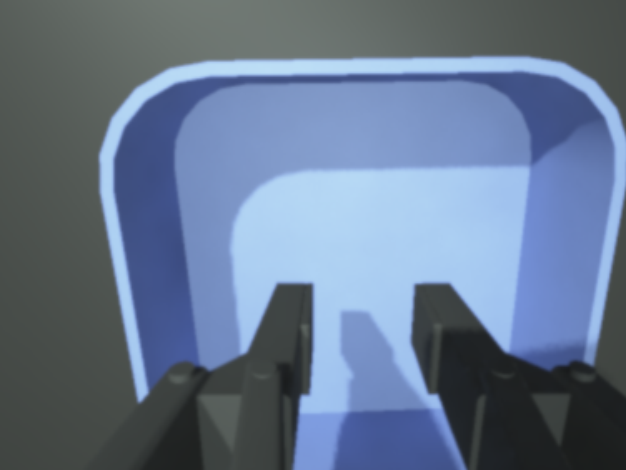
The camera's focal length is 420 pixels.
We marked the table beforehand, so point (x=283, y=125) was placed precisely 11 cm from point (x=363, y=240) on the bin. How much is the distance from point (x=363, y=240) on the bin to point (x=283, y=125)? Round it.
Straight line: 11 cm.
